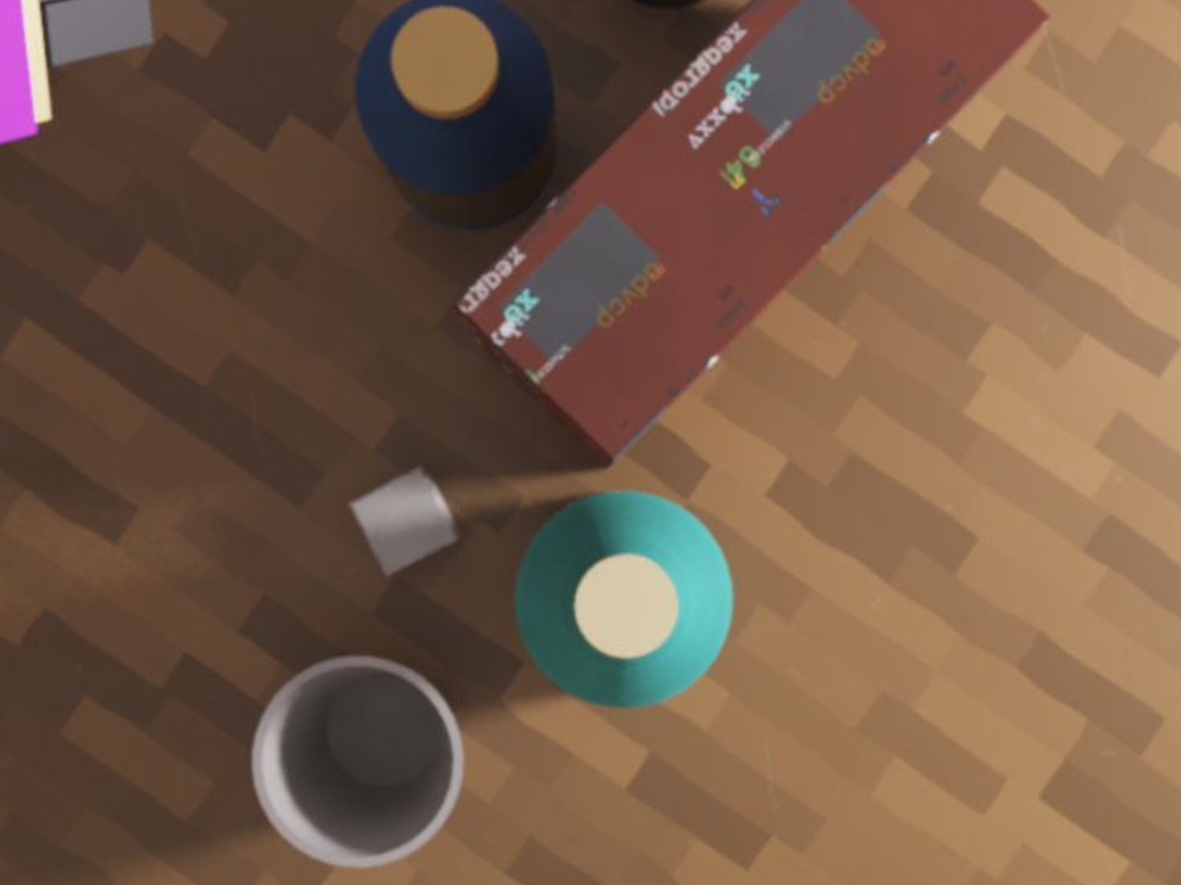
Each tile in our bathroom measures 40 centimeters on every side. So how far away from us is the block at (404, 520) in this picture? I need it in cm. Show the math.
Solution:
Physical size ≈ 2.9 cm
Edges: (367, 540), (443, 500)
Size in pixels = √((443 - 367)² + (540 - 500)²) = 86 px
Focal length ≈ 2470 px
Distance from the camera = focal length × physical size / size in pixels = 2470 × 2.9 / 86 = 83.3 cm
